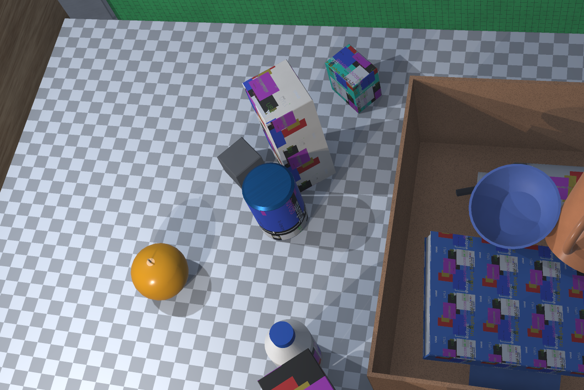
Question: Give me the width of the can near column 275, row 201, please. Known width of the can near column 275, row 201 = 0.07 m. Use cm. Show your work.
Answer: True size ≈ 7.0 cm (your figure)
There's nothing to calculate: the width is 7.0 cm.
